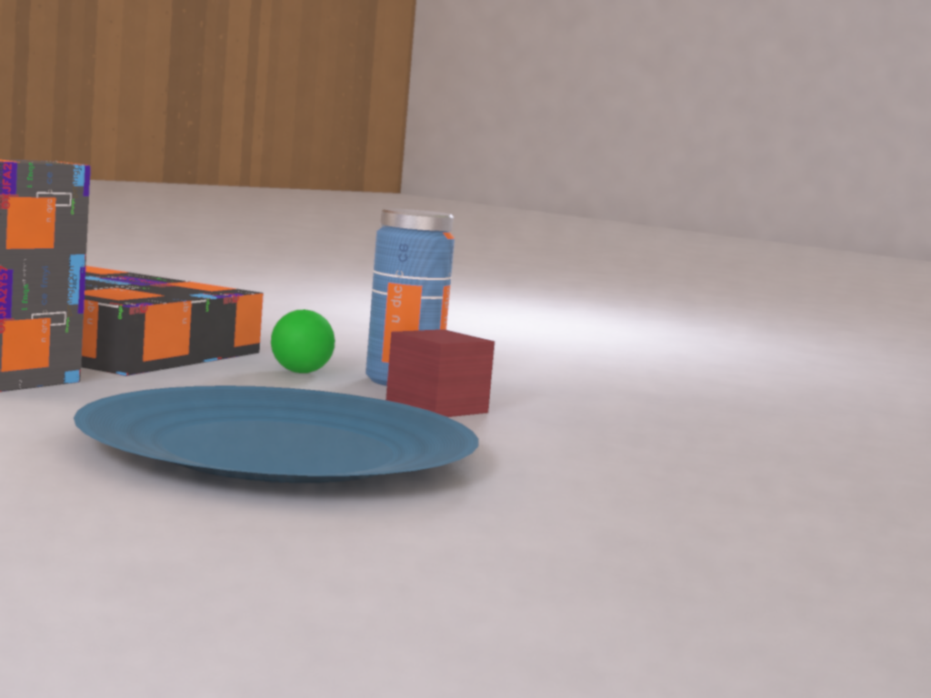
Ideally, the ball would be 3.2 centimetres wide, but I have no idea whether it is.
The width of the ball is 5.5 centimetres.
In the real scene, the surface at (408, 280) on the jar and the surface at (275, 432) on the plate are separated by 25.4 centimetres, point to point.
